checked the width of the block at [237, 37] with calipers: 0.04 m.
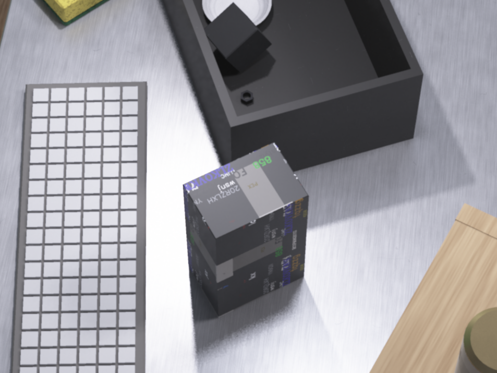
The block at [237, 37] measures 0.04 m across.
